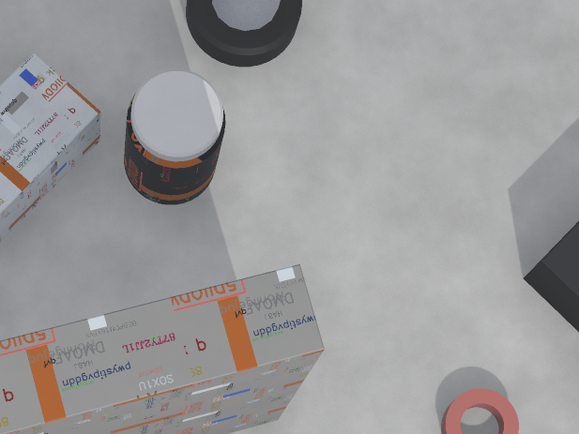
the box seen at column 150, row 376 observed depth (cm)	113.3
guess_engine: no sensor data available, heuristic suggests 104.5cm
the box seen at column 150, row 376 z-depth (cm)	113.3
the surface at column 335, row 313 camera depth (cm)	145
